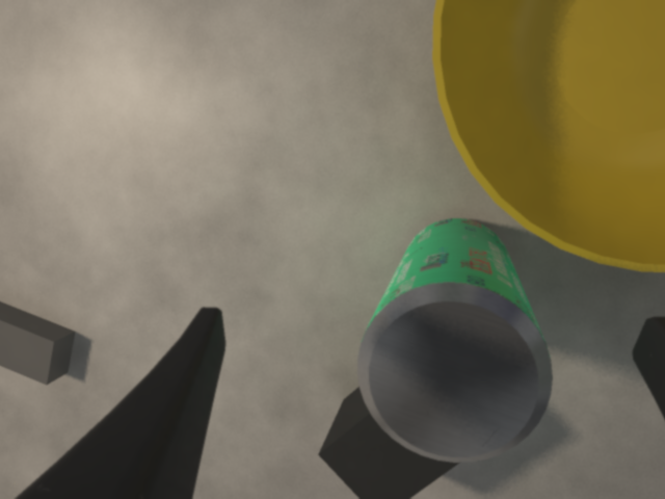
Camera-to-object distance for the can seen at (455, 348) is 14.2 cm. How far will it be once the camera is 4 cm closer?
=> 10.2 cm
